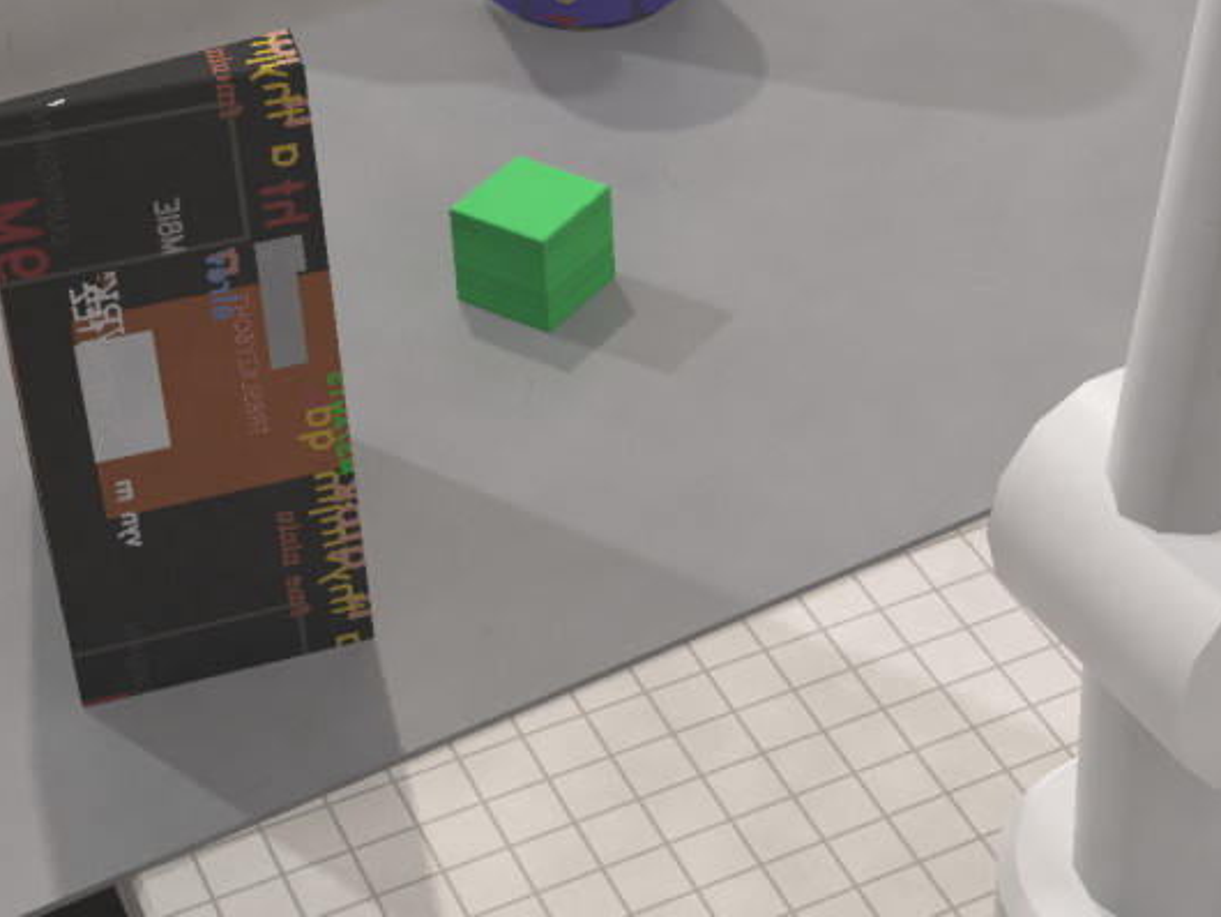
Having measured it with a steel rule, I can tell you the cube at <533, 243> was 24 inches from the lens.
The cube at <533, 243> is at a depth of 24 inches.
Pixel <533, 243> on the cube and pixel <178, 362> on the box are 4.8 inches apart.
